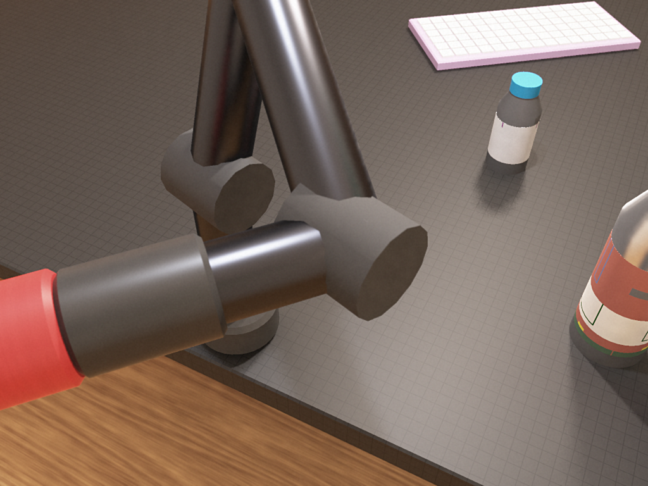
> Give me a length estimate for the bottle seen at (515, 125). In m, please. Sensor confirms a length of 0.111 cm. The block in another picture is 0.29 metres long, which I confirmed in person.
0.111 cm can't be right. It looks like about 0.111 metres.
